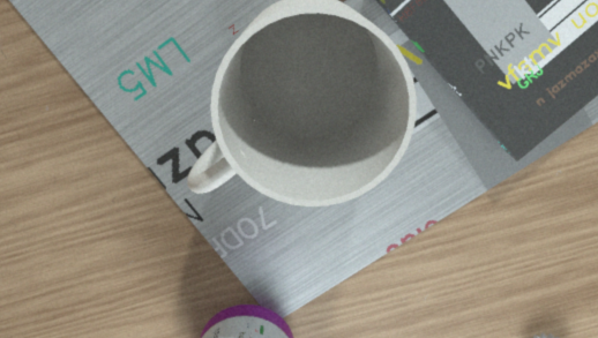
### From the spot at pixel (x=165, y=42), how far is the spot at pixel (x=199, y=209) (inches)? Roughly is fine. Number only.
4

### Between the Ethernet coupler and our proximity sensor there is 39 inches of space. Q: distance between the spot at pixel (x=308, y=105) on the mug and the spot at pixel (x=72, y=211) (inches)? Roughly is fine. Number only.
7

